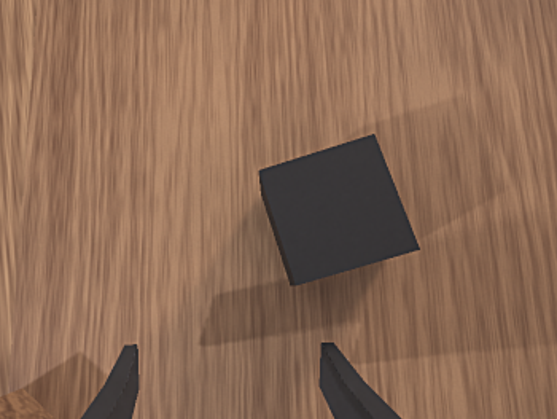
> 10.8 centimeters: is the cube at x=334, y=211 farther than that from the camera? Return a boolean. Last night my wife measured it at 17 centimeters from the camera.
true
